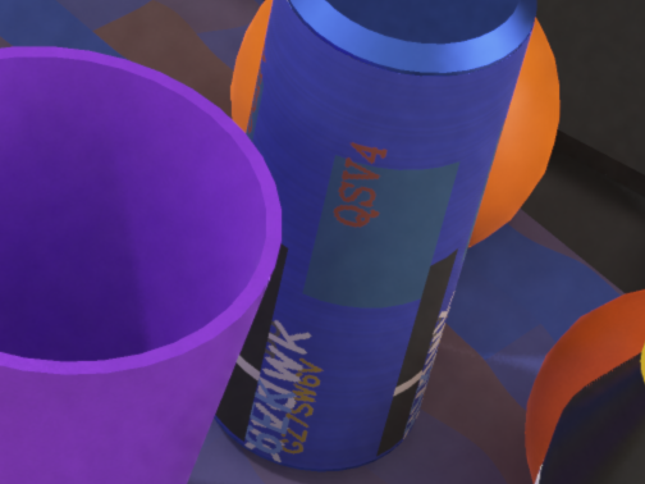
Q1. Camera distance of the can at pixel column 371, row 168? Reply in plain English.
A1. It's roughly 54 centimetres from the lens.

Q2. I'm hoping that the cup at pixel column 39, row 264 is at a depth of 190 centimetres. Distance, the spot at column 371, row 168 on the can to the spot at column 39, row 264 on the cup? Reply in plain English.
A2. It's about 7.7 centimetres.

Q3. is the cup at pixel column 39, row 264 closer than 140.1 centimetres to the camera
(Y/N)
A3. Y

